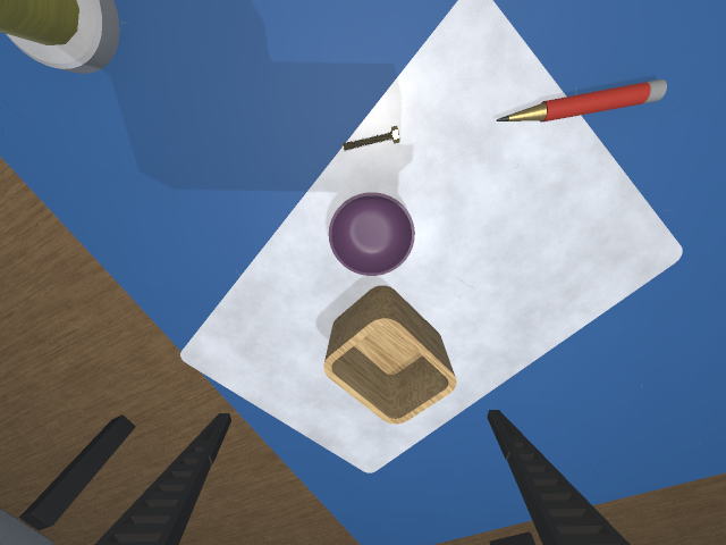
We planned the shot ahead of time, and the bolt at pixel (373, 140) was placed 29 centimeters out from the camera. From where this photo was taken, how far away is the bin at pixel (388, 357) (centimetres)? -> 40
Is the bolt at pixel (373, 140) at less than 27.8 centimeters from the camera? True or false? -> false
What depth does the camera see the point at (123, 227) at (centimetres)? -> 34.3
